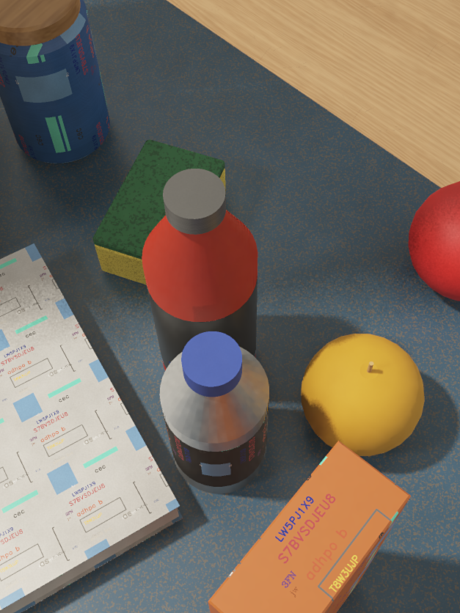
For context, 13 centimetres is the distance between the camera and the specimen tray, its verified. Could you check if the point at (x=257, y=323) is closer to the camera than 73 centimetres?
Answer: yes
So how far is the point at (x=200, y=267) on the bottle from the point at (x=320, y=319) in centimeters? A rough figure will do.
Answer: 17
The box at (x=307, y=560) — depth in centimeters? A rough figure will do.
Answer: 32
